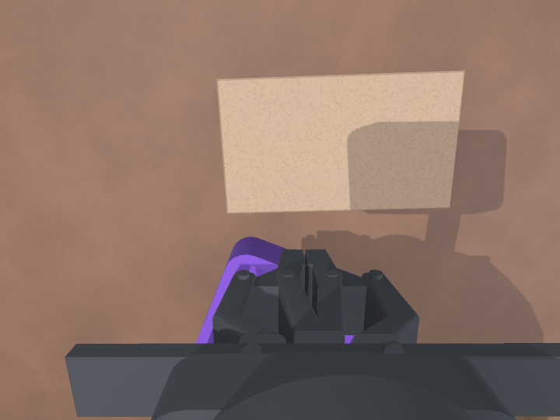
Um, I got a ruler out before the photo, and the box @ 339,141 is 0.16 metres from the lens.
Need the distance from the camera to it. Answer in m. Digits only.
0.16
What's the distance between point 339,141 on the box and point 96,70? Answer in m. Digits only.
0.134
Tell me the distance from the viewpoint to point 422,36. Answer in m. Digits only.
0.179
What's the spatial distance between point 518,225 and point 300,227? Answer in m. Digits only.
0.129
